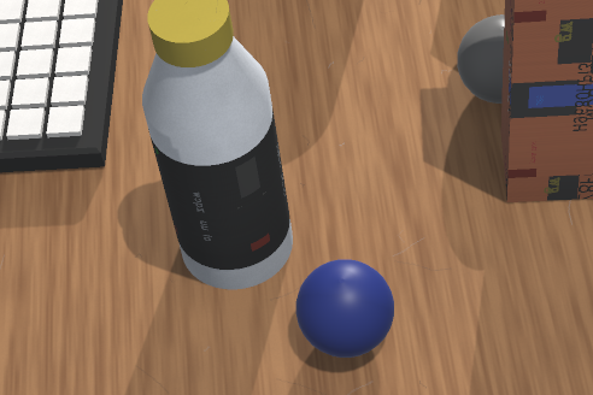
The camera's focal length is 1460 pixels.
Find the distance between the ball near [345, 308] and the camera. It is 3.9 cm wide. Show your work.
Real size = 3.9 cm (given)
Endpoints: (310, 273), (379, 342)
Size in the image = √((379 - 310)² + (342 - 273)²) = 98 px
Depth = focal length · real size / size in the image = 1460 · 3.9 / 98 = 58.1 cm
